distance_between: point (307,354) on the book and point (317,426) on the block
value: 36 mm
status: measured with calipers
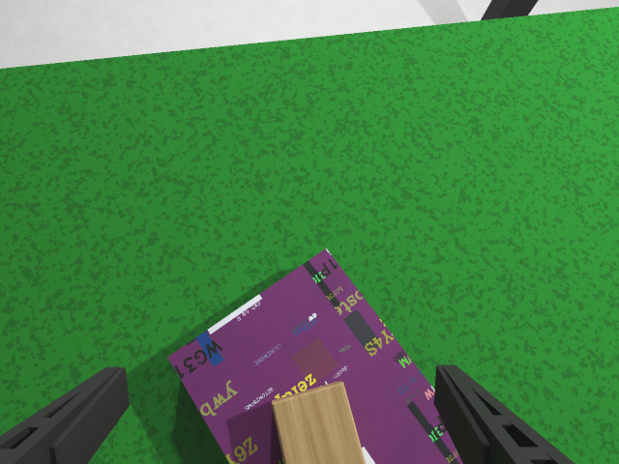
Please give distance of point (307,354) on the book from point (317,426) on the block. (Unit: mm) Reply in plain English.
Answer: I get 36 mm.
